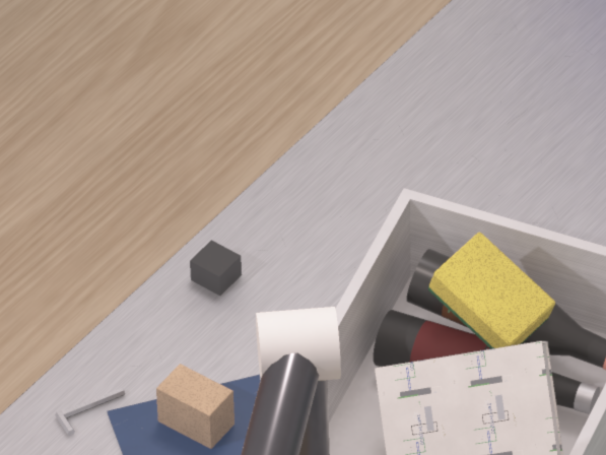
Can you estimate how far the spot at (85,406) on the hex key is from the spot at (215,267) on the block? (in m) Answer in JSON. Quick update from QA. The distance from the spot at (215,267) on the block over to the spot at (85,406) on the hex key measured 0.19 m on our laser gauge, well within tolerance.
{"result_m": 0.19}

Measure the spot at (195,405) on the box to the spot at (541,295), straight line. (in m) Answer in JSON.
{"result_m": 0.32}

